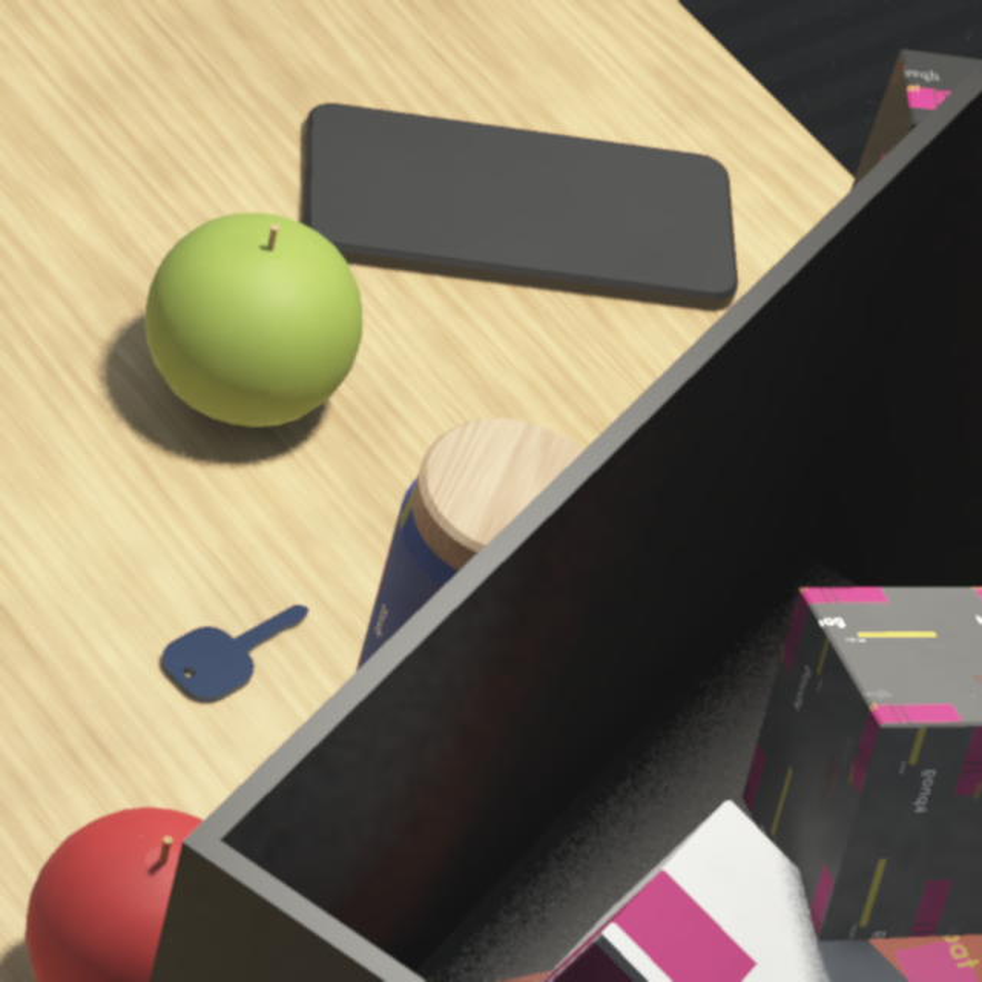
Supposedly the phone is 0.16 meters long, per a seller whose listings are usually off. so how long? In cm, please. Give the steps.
Depth ≈ 146.7 cm
Opposite edges: (303, 177), (734, 236)
Size in the image = √((734 - 303)² + (236 - 177)²) = 435 px
Focal length ≈ 4060 px
Real size = depth × size in the image / focal length = 146.7 × 435 / 4060 = 15.7 cm
